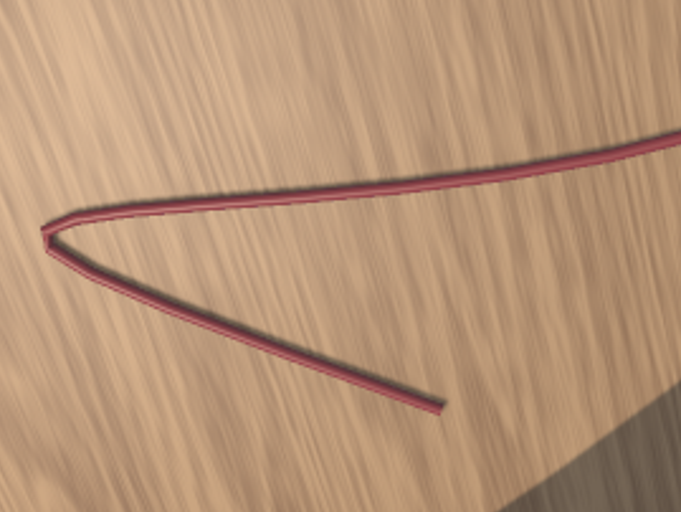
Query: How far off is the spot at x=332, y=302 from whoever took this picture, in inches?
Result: 13.4 inches
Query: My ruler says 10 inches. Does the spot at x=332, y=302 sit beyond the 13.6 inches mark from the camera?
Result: nope
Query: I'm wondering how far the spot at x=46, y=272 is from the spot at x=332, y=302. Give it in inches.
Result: 2.4 inches
